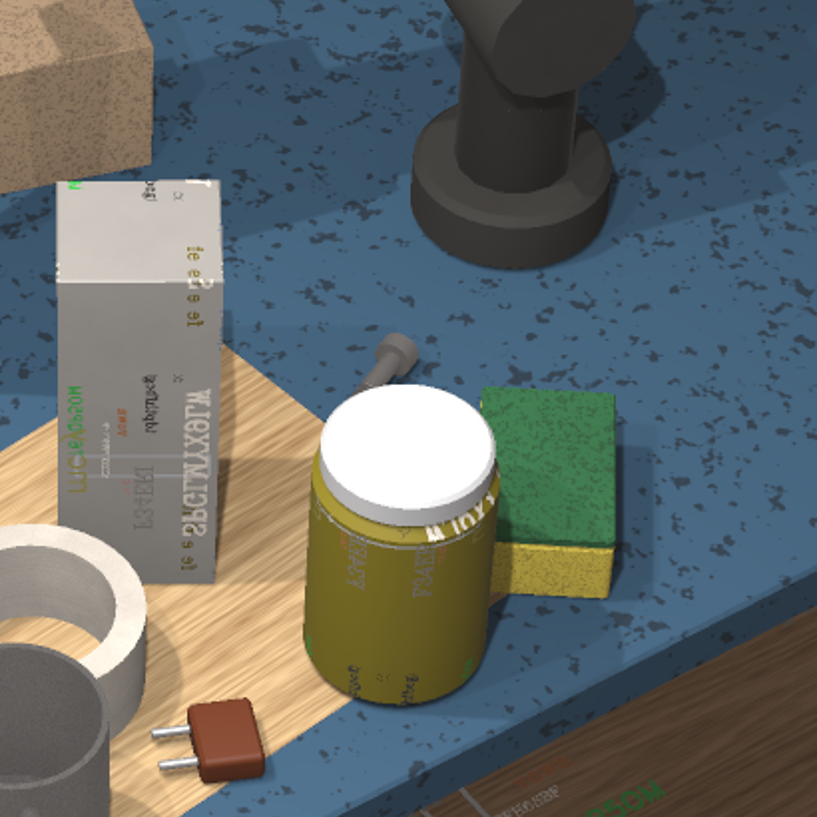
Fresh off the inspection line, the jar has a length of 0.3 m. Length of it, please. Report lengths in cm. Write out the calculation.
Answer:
Actual size = 30.0 cm (your figure)
No estimate is needed, so the answer is 30.0 cm.
